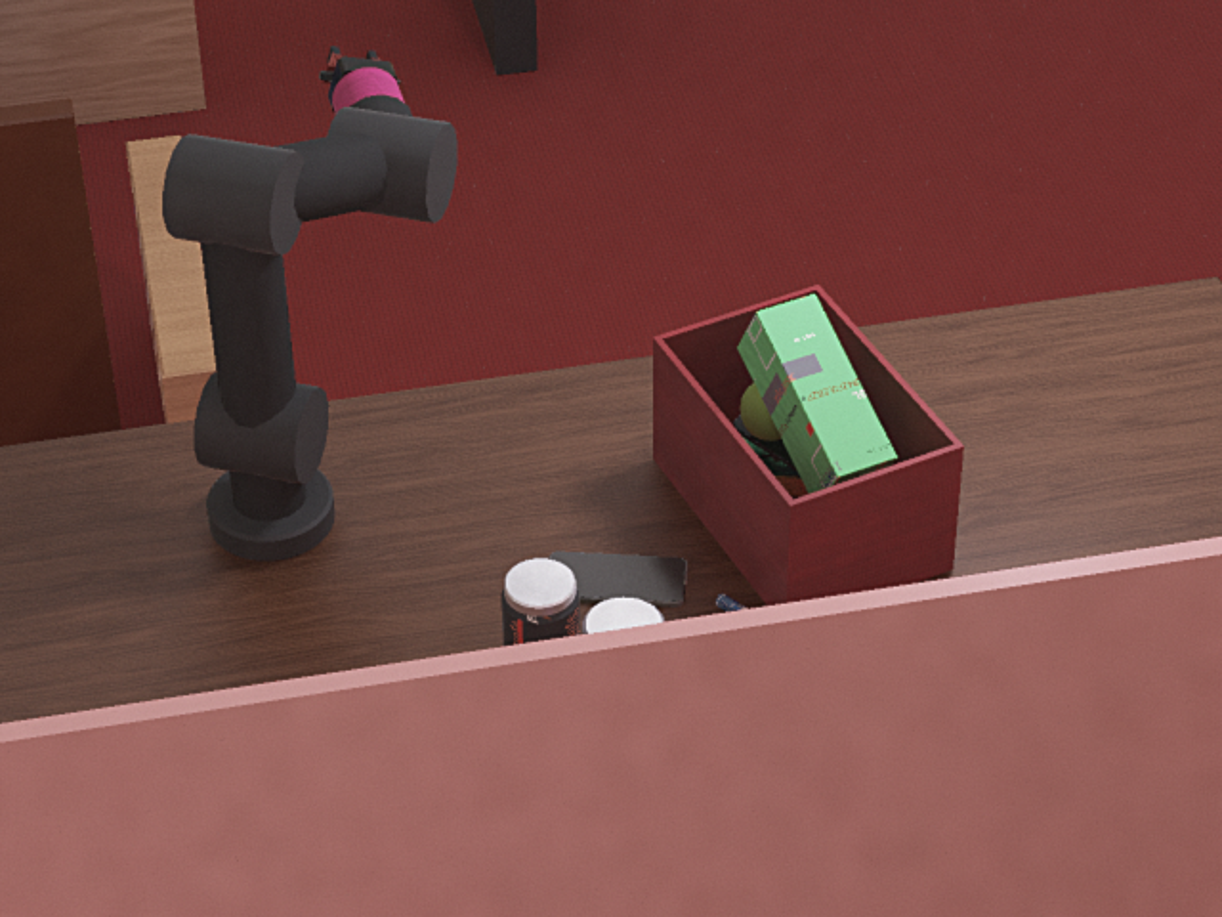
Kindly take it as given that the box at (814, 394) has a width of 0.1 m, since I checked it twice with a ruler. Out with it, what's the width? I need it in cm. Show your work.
True size ≈ 10.0 cm (given)
There's nothing to calculate: the width is 10.0 cm.
